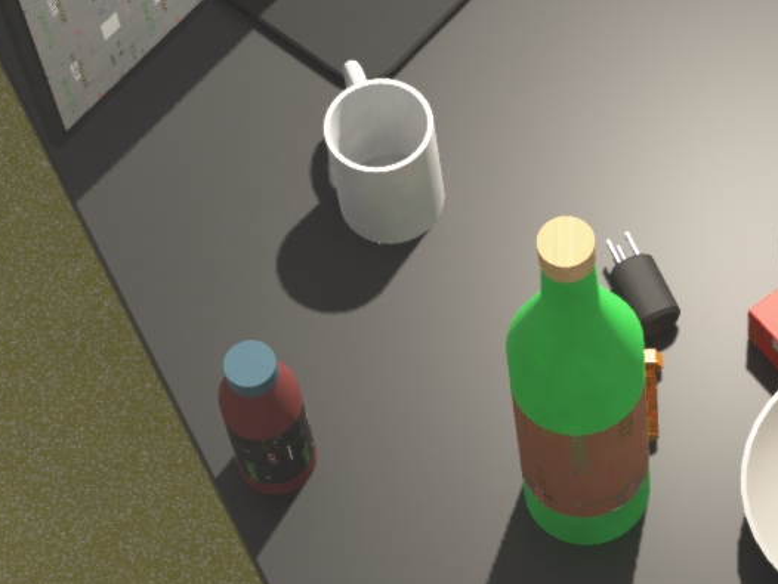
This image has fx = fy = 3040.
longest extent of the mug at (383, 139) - 0.1 meters
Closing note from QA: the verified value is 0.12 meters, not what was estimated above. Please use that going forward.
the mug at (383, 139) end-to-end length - 0.12 meters
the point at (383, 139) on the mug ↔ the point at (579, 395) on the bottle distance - 0.39 meters
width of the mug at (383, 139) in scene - 0.07 meters
